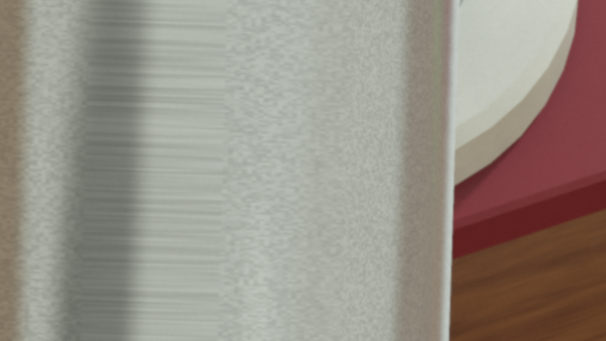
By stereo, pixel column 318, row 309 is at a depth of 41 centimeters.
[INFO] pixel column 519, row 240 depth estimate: 200.4 centimeters
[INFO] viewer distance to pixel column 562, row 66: 85.1 centimeters
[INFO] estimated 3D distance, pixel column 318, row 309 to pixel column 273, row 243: 1.5 centimeters
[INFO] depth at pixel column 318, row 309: 41 centimeters
